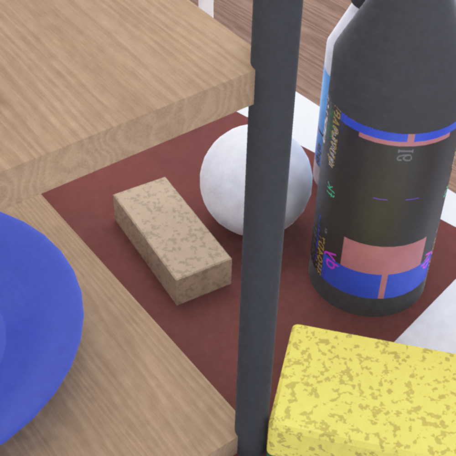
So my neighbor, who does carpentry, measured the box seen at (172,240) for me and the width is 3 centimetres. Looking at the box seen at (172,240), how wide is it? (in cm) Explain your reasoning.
Real size: about 3.0 cm (from the question)
So the width is 3.0 cm.
